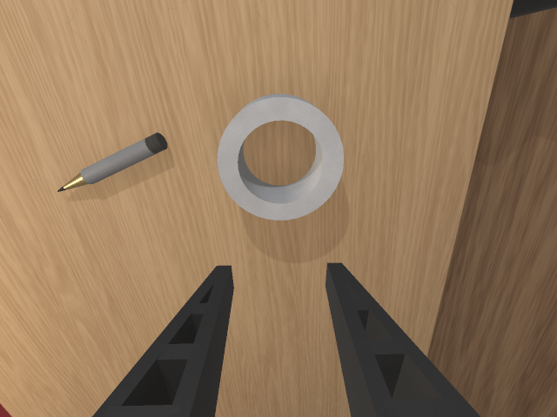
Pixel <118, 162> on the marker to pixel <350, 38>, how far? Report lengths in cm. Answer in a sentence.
My estimate is 24.6 cm.
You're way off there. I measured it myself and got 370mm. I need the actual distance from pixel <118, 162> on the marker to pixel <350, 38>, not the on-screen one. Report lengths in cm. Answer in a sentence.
You said it's 37 cm.
